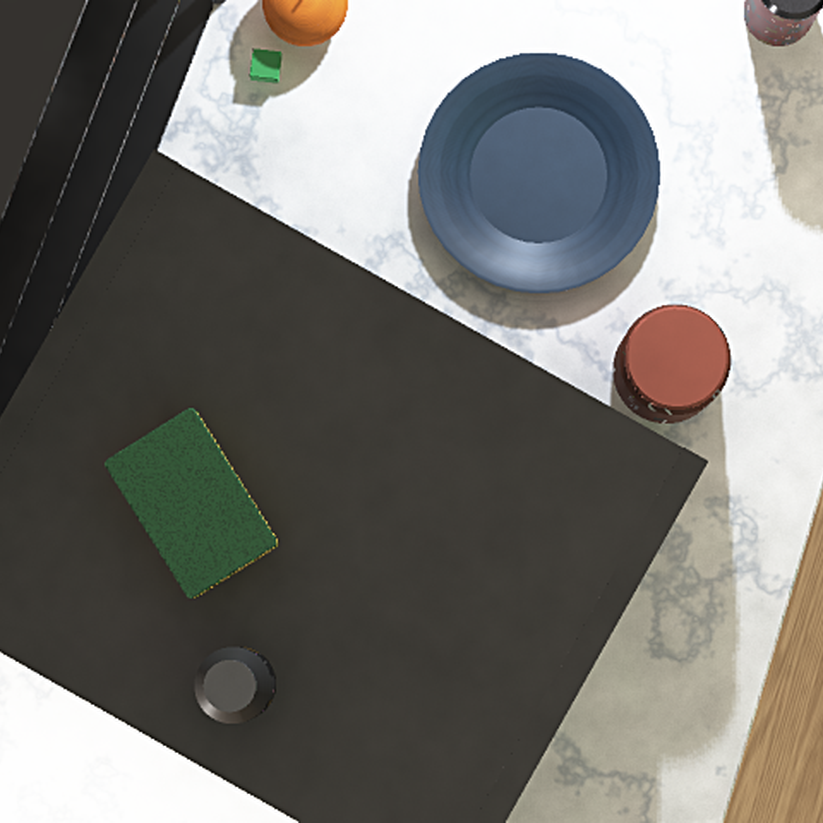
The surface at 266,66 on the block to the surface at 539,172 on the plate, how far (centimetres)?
Roughly 22 centimeters.
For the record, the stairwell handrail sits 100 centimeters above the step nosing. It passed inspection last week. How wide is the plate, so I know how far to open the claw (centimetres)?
Something like 18 centimeters.
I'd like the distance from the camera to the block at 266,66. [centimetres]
It's 291 centimeters away.
